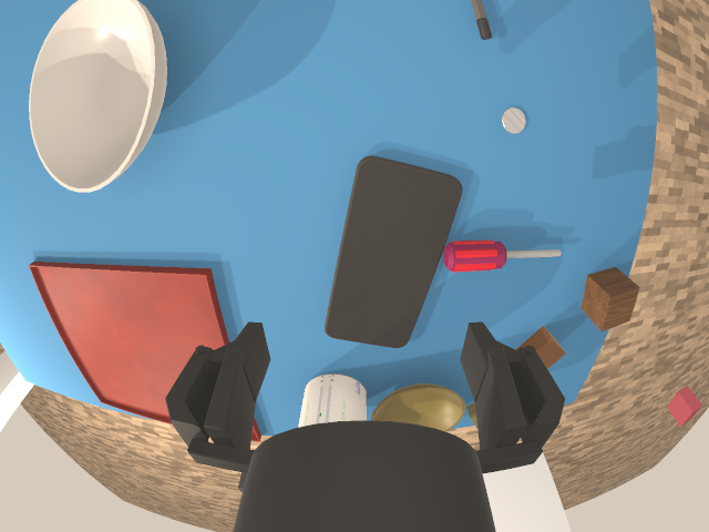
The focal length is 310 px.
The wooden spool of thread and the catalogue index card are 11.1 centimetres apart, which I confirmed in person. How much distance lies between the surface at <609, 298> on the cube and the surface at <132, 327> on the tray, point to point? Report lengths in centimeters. 48.4 centimetres
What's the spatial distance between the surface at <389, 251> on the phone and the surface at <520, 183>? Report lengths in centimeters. 11.5 centimetres
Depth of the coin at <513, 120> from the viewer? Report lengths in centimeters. 18.3 centimetres
